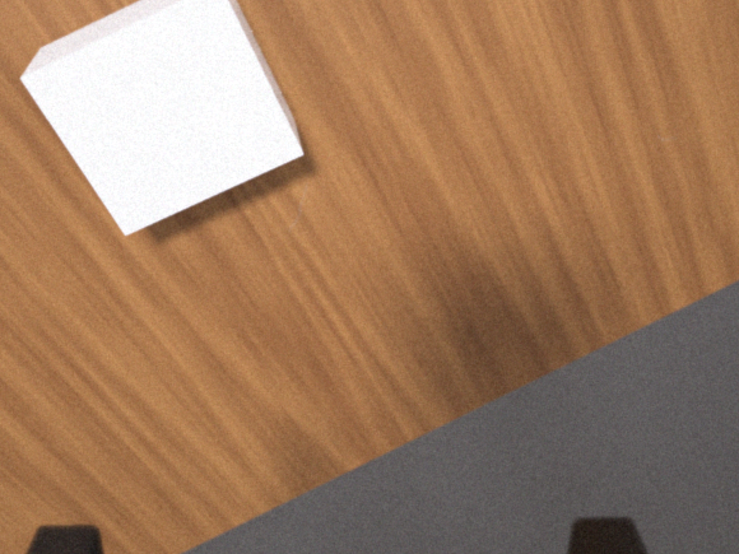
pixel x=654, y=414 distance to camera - 1.393 metres
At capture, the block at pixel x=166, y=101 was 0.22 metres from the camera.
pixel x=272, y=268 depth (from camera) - 0.286 metres
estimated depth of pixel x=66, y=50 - 0.216 metres
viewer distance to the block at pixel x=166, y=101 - 0.22 metres
